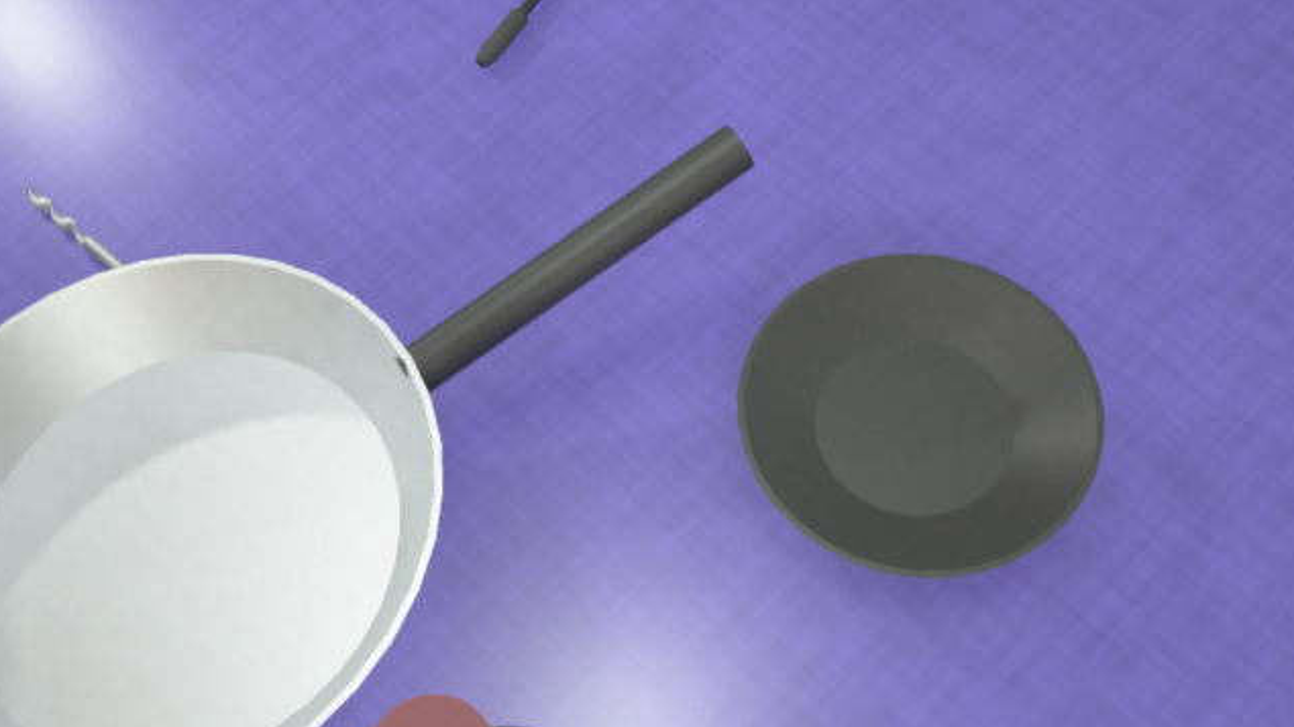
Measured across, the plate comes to 6 in.
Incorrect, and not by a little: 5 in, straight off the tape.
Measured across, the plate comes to 5 in.
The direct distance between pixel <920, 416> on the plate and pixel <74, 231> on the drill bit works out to 14 in.
